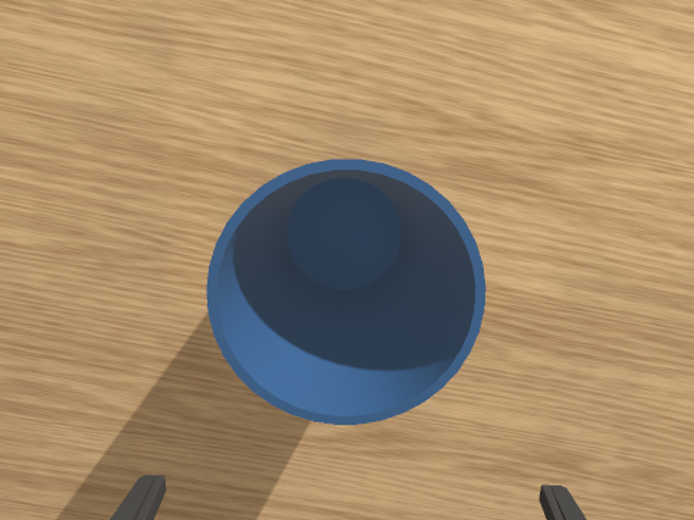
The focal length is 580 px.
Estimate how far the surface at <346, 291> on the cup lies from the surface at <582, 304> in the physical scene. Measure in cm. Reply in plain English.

From the surface at <346, 291> on the cup to the surface at <582, 304> it is 11.1 centimetres.

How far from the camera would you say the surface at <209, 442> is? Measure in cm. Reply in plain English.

Along the camera's viewing axis, the surface at <209, 442> is 28.8 centimetres out.

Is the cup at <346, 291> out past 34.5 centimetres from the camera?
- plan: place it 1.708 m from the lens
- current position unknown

No

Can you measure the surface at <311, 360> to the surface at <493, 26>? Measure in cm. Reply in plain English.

The vector from the surface at <311, 360> to the surface at <493, 26> has a length of 15.5 centimetres.

